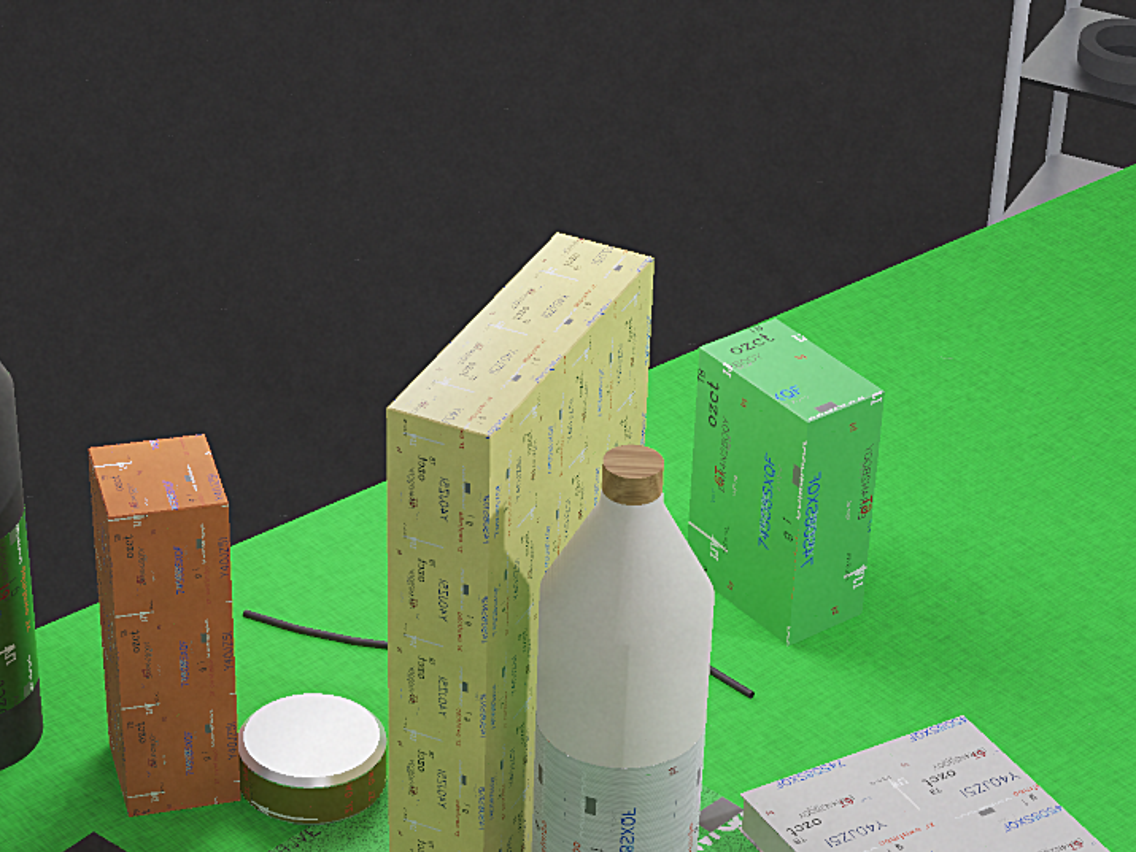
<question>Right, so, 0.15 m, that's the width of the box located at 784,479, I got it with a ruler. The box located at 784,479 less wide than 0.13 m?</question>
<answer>No</answer>
